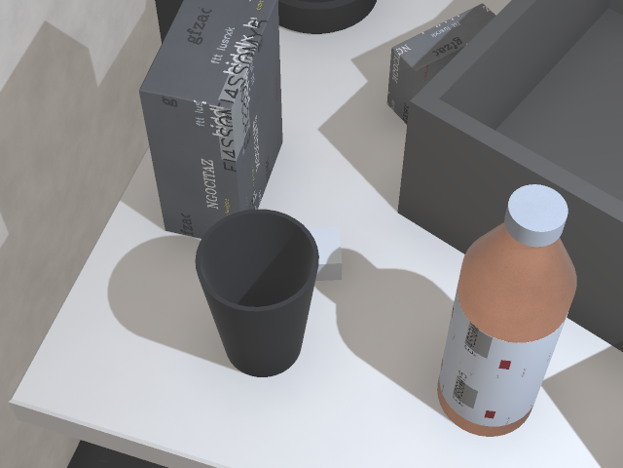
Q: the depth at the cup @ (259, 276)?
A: 70.6 centimeters
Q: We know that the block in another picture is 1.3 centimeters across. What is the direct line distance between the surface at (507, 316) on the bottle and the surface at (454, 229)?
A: 19 centimeters
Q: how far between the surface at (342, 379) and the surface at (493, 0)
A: 39 centimeters
